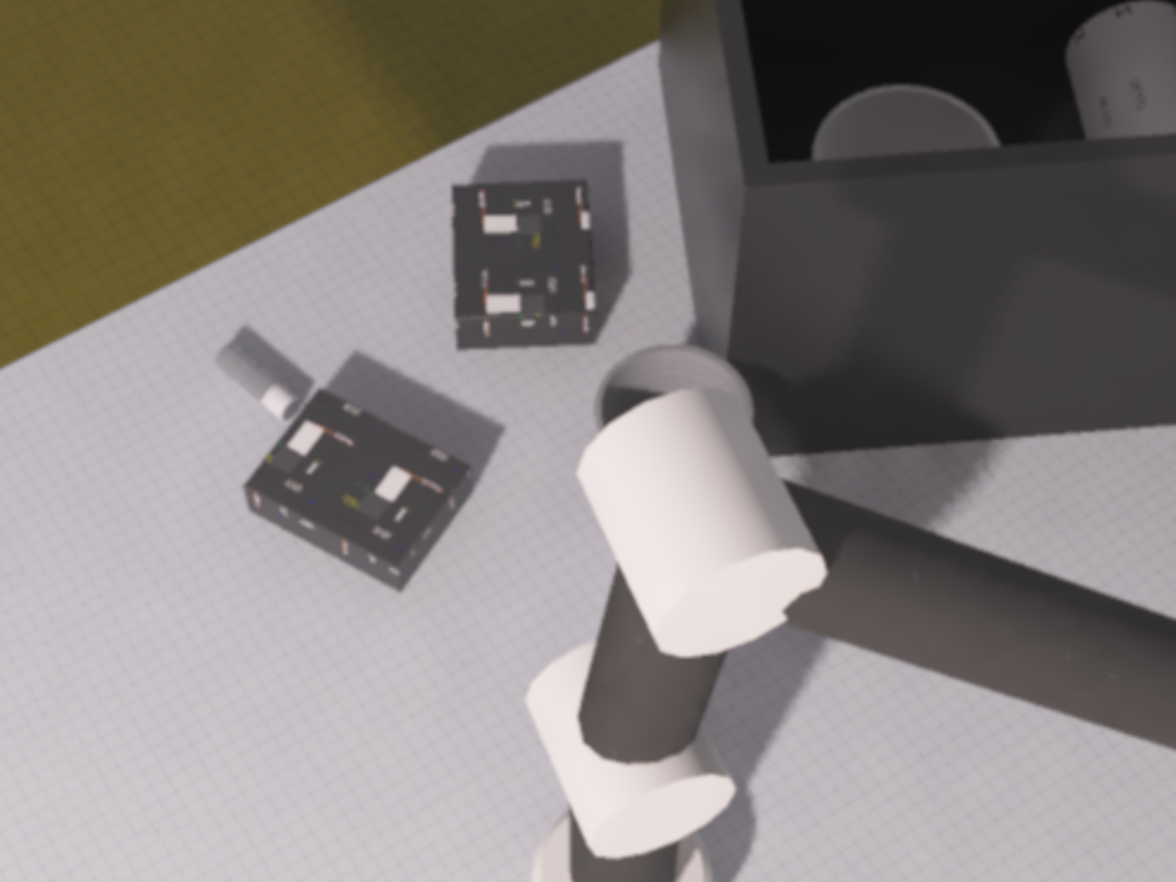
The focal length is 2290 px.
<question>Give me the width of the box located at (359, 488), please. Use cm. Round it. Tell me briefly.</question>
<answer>The box located at (359, 488): about 9cm.</answer>
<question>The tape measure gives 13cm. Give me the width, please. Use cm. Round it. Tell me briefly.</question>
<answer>13cm wide.</answer>
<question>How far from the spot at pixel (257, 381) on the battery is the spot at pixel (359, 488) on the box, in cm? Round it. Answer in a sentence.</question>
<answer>I get 13cm.</answer>
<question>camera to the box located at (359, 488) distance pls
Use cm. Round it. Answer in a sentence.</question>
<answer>That's 154cm.</answer>
